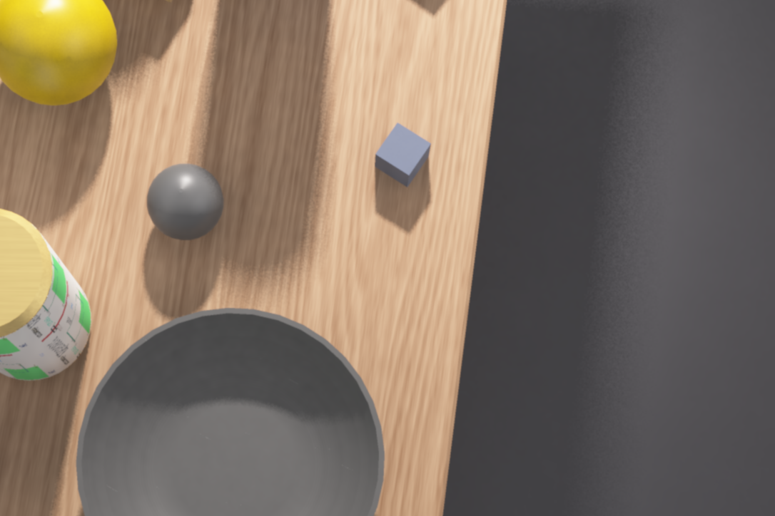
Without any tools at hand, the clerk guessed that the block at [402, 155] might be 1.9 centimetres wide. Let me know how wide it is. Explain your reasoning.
Depth ≈ 82.8 cm
Opposite edges: (384, 142), (420, 166)
Span in pixels = √((420 − 384)² + (166 − 142)²) = 43 px
Focal length ≈ 1480 px
Actual span = depth × span in pixels / focal length = 82.8 × 43 / 1480 = 2.4 cm
